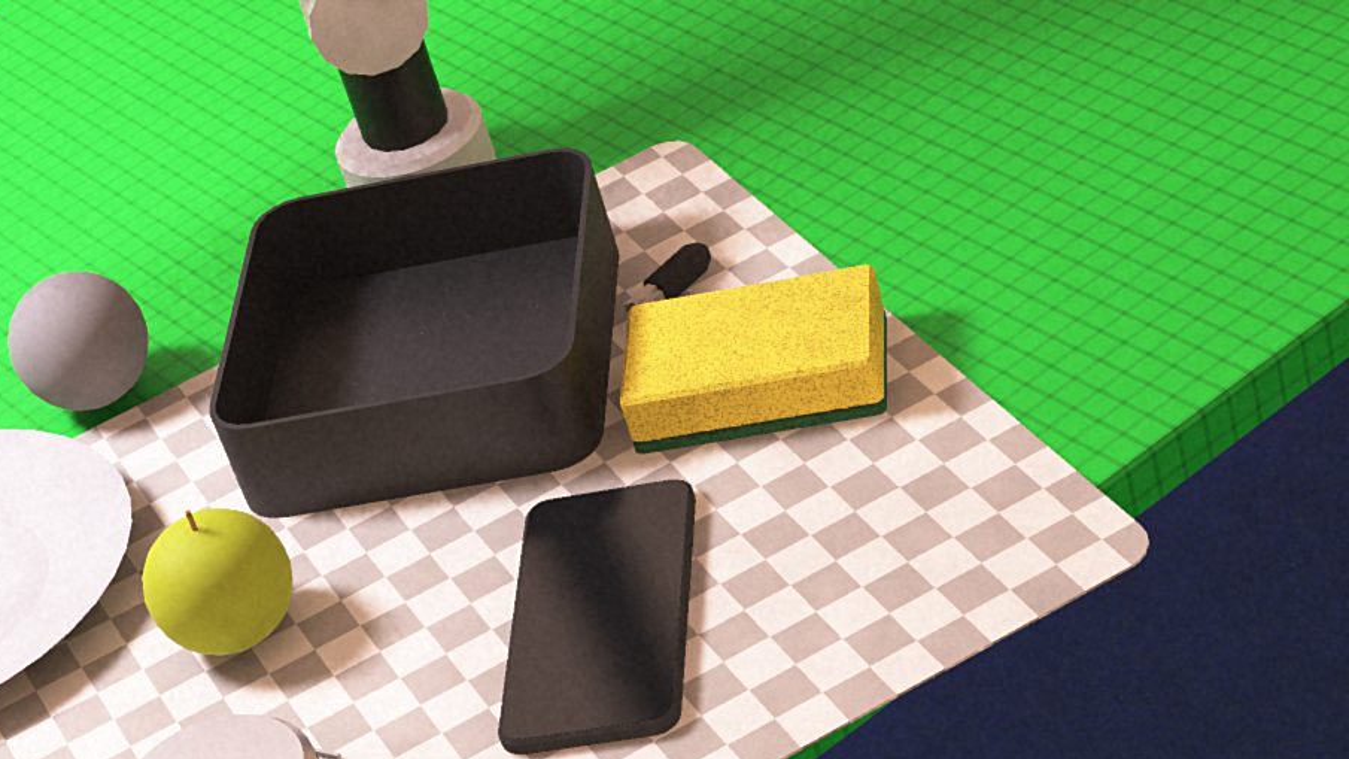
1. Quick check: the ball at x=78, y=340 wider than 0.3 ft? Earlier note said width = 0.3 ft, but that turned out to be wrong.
Nope
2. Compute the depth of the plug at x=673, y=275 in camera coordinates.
5 ft
